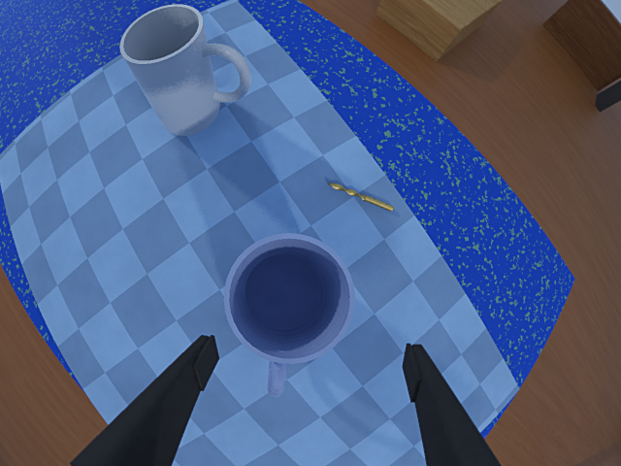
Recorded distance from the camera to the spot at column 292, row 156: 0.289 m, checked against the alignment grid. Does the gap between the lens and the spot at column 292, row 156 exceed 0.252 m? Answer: yes
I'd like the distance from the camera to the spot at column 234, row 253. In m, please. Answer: ~0.267 m
